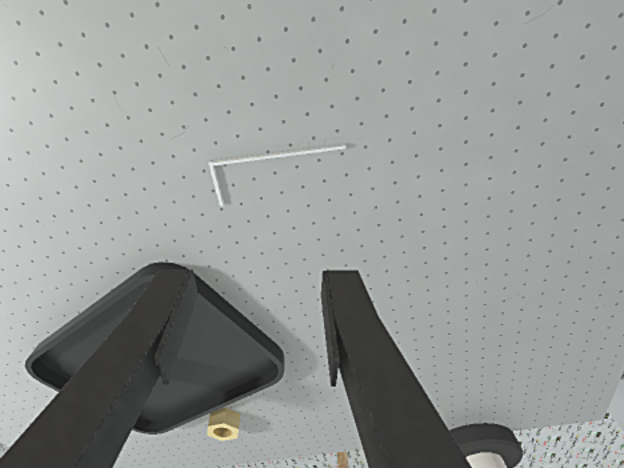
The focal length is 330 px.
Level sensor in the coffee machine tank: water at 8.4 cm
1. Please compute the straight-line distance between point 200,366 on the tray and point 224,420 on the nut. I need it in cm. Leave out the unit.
7.8
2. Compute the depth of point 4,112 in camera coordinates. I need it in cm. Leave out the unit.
17.5
